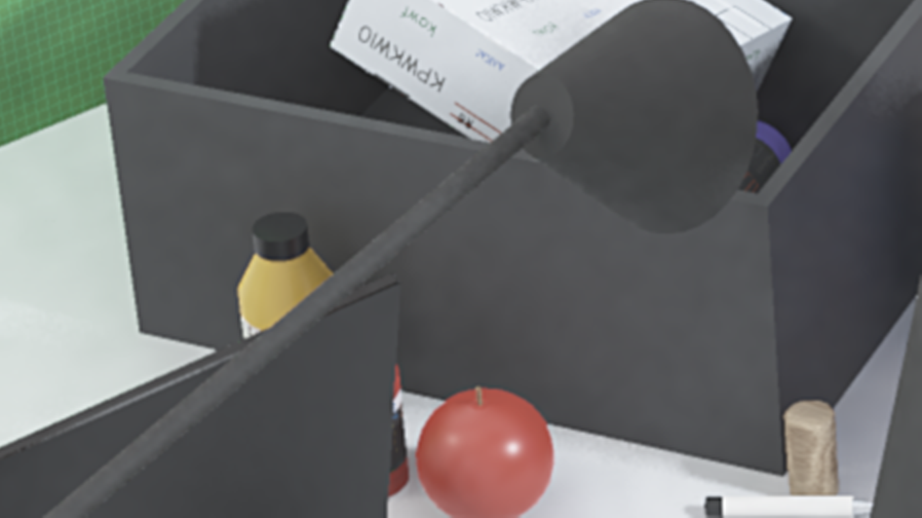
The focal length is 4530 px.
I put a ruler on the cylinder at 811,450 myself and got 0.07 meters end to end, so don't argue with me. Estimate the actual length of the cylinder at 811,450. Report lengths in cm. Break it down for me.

Actual span ≈ 7.0 cm (your figure)
There's nothing to calculate: the length is 7.0 cm.
